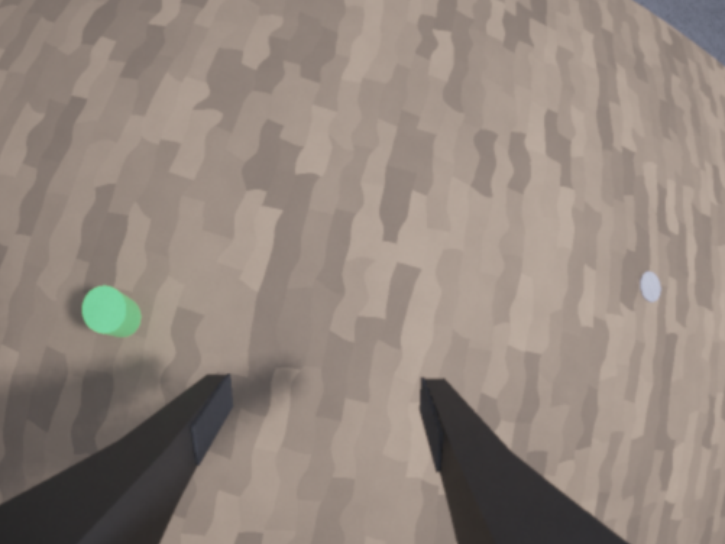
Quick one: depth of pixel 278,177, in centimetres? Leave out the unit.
24.2

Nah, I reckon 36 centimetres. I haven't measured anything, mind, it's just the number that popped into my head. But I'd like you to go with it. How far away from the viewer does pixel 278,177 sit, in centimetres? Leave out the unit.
24.2

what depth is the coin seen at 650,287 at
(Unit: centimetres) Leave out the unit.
29.4

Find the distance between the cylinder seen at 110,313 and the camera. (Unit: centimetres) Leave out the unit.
17.8

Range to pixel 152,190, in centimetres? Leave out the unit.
22.3

